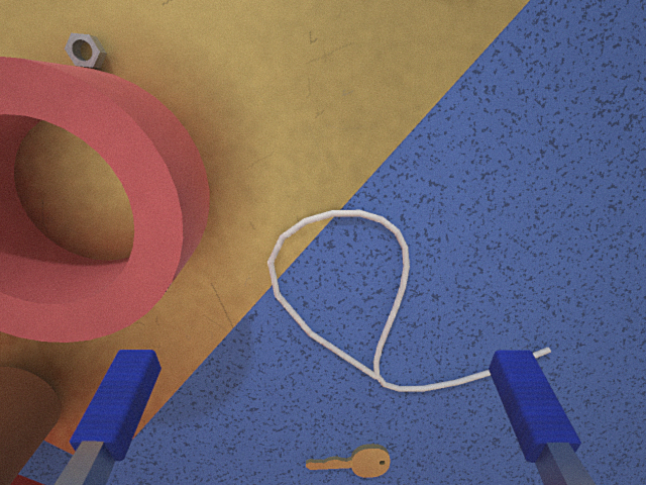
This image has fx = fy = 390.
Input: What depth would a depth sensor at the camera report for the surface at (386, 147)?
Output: Approximately 19.7 cm
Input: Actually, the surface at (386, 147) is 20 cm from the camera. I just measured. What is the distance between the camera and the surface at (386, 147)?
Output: 20 cm
